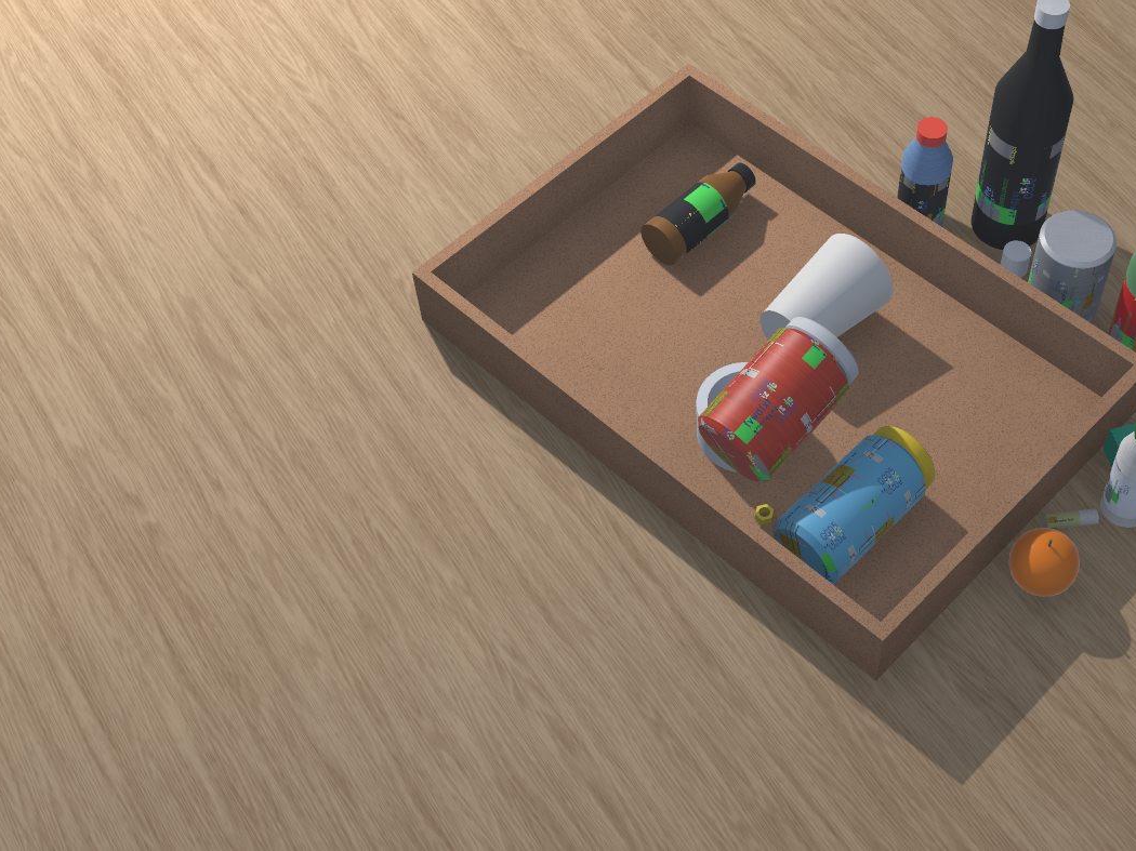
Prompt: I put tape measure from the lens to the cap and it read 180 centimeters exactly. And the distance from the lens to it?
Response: Depth: 180 centimeters.

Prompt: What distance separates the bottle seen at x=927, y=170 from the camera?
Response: Depth: 177 centimeters.

